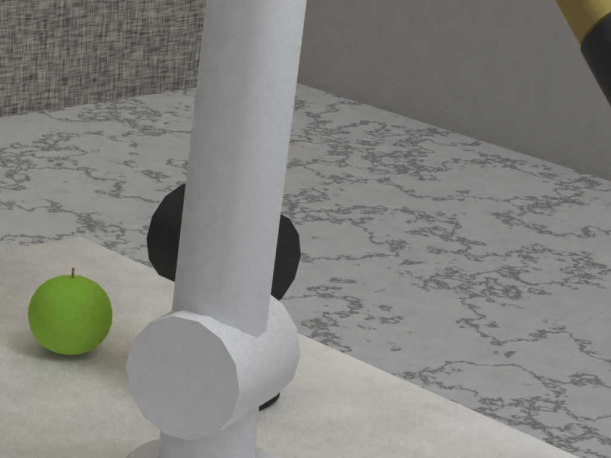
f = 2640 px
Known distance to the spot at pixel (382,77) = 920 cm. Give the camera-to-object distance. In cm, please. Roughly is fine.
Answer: 920 cm
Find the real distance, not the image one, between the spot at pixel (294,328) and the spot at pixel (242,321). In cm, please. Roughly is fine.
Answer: 11 cm
